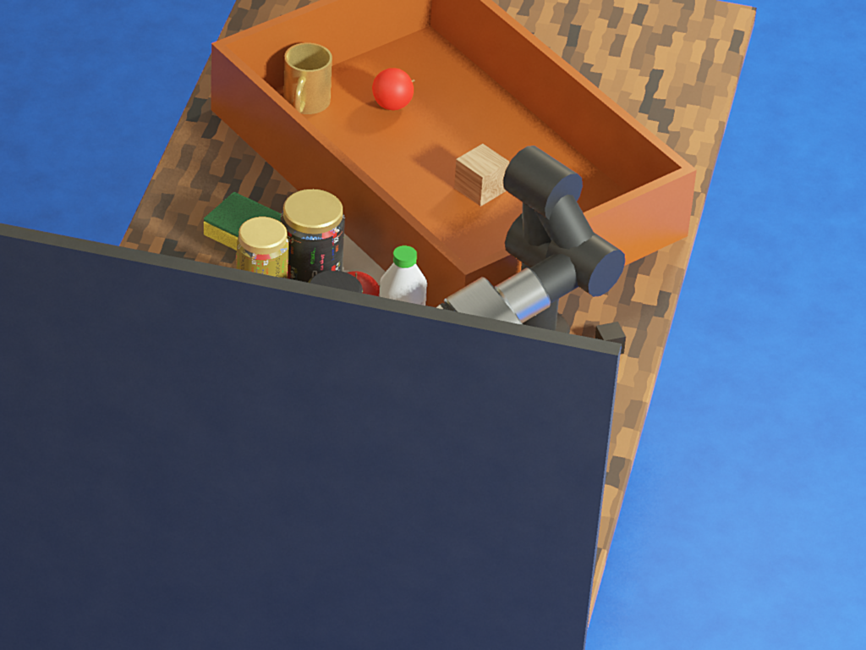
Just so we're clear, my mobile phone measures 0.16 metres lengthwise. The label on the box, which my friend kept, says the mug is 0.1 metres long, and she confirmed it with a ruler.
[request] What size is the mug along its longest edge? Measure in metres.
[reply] No need to estimate: it's 0.1 metres.
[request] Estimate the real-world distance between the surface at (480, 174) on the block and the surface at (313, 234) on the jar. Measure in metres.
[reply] Straight line: 0.3 metres.
